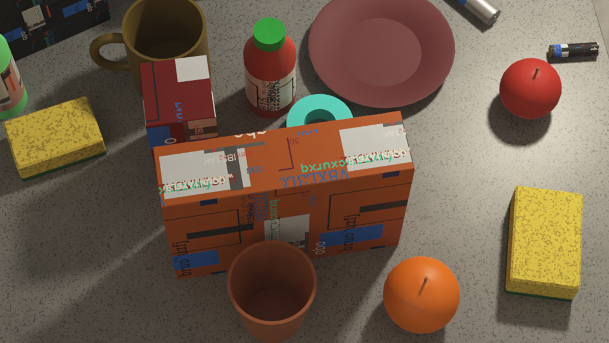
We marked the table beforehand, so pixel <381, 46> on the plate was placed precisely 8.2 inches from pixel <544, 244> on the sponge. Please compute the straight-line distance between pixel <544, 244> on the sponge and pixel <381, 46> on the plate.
The answer is 8.2 inches.

